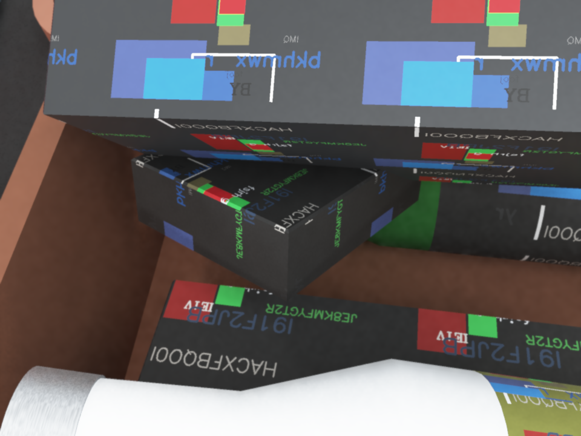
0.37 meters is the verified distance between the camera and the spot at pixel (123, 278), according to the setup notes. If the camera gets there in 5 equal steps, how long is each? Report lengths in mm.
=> 74 mm.
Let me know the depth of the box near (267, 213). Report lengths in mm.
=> 251 mm.
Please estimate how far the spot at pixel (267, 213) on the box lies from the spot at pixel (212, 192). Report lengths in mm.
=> 30 mm.
